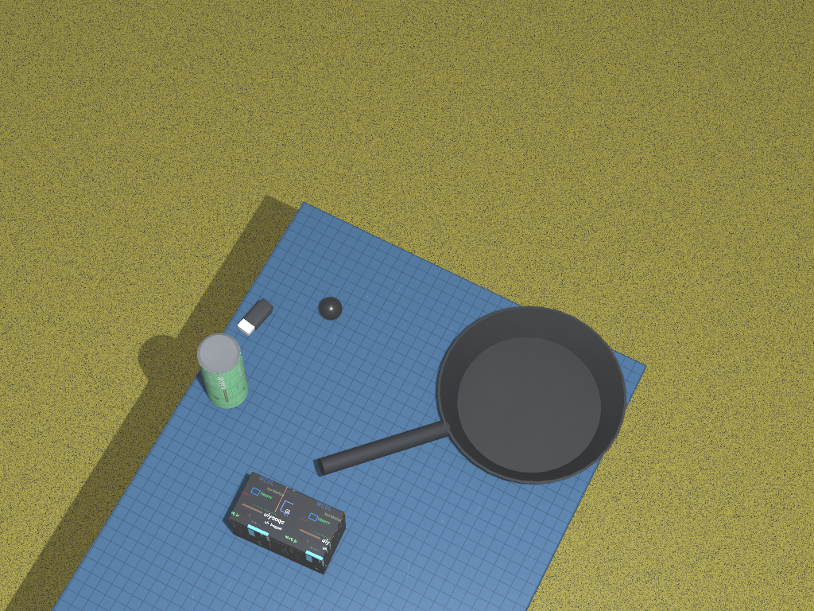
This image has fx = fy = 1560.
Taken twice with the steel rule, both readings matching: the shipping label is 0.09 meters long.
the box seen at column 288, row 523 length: 0.13 meters.
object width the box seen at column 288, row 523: 0.08 meters.
